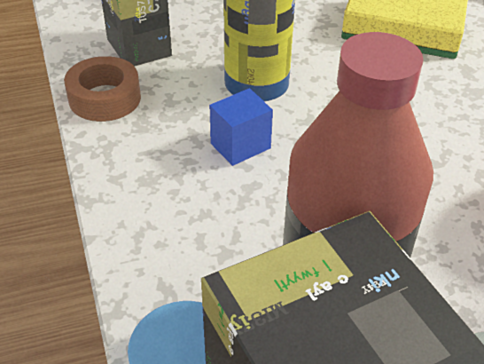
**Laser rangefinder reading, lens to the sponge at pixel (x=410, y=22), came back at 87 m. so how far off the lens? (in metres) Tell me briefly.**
That 87 m doesn't fit this picture. I'd estimate 0.55 m.

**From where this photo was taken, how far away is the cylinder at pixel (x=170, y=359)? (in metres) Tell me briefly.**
Somewhere near 0.342 m.

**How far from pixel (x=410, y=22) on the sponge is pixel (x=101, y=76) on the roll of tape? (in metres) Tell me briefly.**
Around 0.244 m, point to point.

